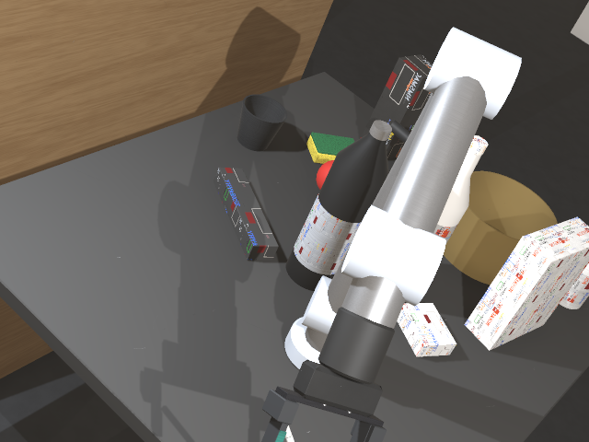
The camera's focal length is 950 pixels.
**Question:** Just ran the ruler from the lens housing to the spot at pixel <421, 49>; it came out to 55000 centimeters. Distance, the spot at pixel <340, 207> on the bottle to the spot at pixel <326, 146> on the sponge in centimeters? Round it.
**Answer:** 41 centimeters.

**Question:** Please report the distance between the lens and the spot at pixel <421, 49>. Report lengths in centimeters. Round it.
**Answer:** It looks closer to 399 centimeters, so I'd double-check that 55000 centimeters.

